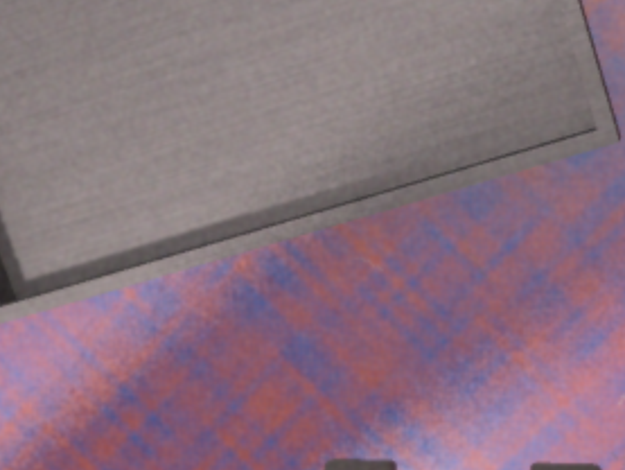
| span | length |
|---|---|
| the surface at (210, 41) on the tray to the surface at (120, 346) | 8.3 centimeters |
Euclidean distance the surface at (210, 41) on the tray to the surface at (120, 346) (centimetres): 8.3
